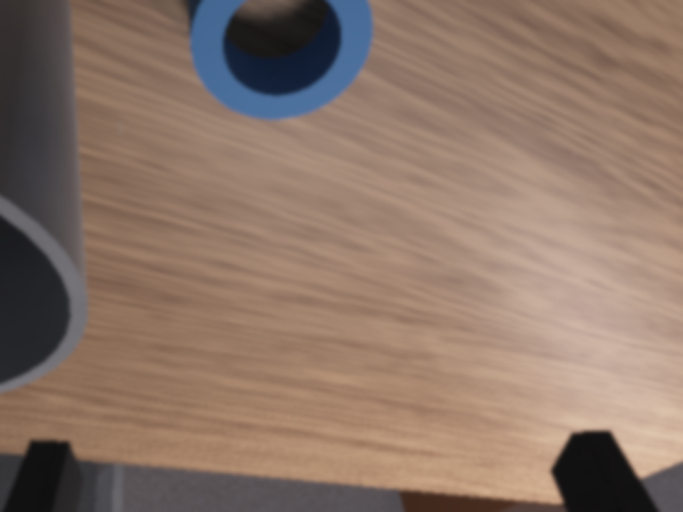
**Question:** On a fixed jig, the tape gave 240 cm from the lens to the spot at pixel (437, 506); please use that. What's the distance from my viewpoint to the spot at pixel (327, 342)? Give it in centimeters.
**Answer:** 30.3

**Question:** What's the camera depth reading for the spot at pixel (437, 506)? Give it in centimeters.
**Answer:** 240

